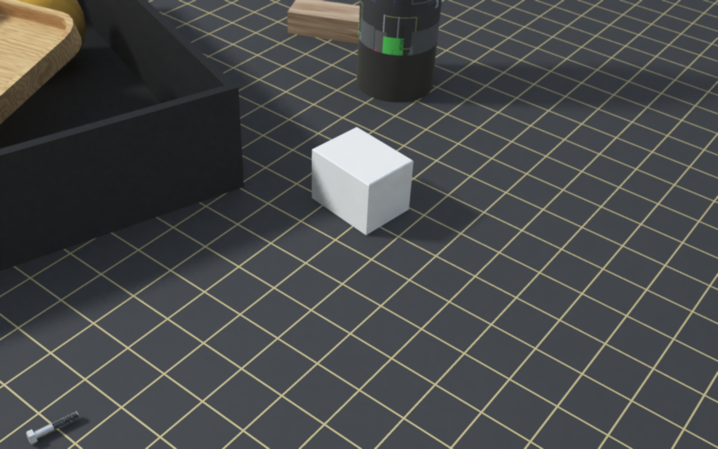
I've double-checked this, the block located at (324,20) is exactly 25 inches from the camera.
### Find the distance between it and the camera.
25 inches

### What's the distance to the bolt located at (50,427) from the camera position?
14 inches

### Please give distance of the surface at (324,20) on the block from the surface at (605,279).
12 inches

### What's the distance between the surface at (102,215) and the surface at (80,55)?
8 inches

